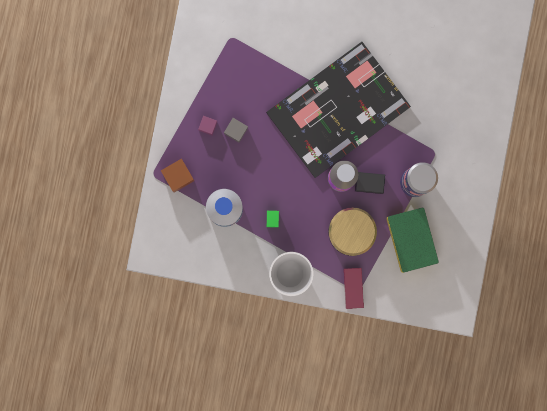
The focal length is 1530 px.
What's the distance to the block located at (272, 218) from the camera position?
270 cm.
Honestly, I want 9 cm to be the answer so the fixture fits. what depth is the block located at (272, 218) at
270 cm.
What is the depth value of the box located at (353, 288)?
270 cm.
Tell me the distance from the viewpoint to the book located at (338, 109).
272 cm.
